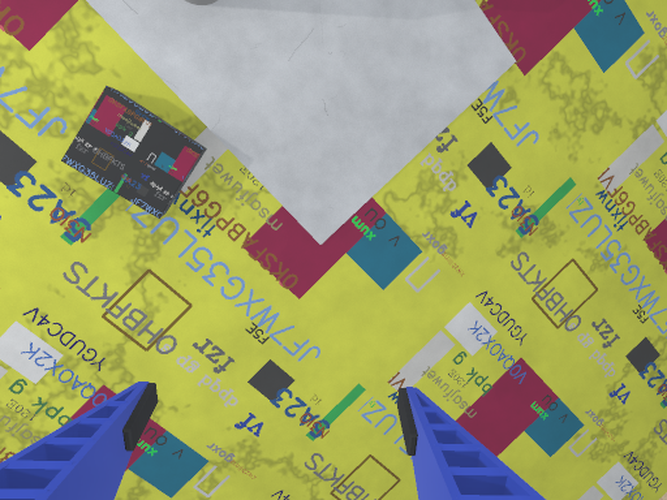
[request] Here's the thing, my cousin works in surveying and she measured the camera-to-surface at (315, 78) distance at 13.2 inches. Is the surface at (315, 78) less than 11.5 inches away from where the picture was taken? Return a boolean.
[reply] false
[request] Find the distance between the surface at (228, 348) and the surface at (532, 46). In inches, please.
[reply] approx. 13.2 inches
